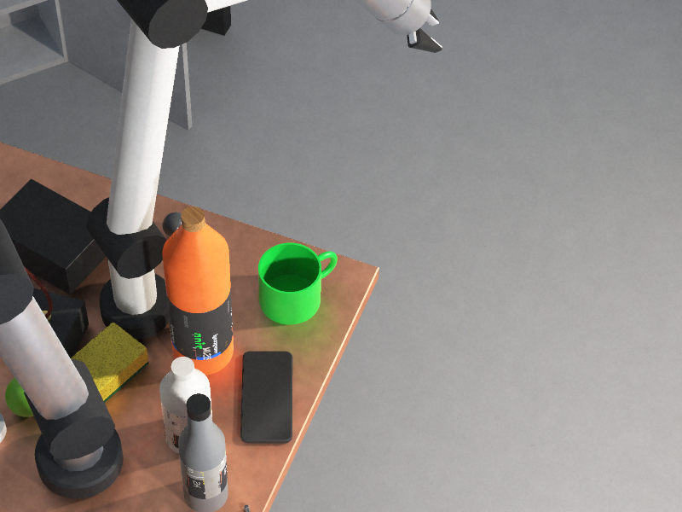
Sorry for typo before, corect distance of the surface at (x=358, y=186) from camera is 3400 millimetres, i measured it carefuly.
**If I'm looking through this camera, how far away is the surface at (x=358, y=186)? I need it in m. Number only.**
3.4

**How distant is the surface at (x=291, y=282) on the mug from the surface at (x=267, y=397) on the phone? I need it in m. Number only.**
0.21

